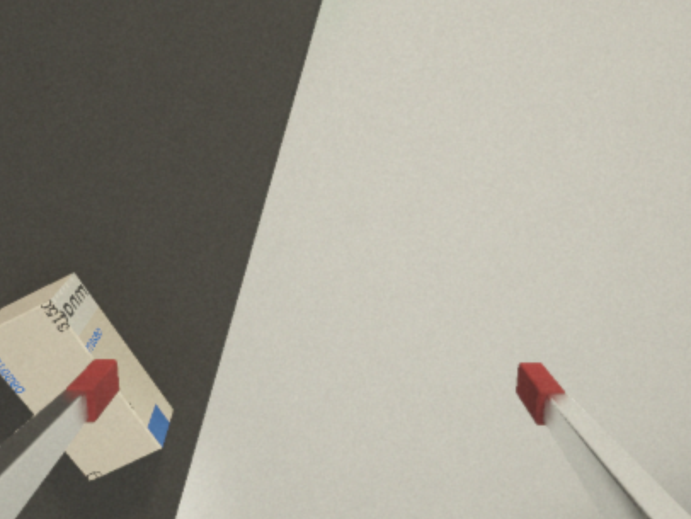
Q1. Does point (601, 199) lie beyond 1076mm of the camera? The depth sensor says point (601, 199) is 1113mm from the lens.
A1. Yes.

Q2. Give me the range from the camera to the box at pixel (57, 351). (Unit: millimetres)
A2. 258mm.

